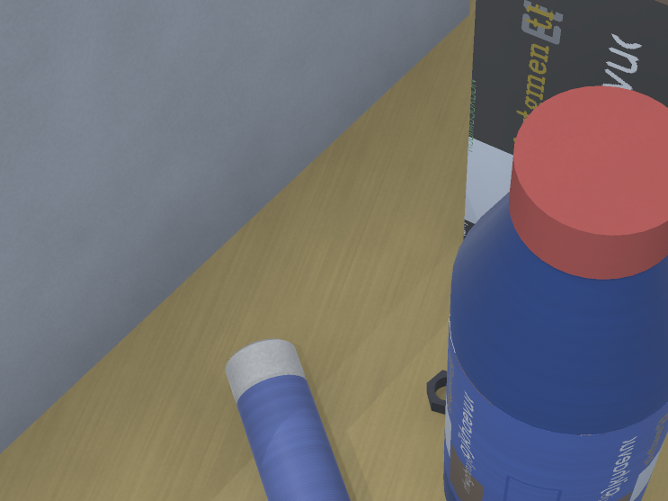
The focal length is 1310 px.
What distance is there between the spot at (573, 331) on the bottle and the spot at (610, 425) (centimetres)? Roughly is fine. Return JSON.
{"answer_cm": 3}

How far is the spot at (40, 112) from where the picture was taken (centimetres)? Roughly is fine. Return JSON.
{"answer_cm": 27}

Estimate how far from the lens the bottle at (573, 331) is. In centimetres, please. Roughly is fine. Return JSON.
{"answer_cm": 22}

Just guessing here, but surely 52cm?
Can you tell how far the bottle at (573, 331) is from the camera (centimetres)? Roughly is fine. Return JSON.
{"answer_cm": 22}

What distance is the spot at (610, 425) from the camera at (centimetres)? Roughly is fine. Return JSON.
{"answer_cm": 24}

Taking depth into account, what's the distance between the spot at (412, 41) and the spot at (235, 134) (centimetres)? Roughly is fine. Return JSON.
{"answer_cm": 8}

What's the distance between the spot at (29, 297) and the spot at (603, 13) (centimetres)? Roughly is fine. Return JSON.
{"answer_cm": 14}

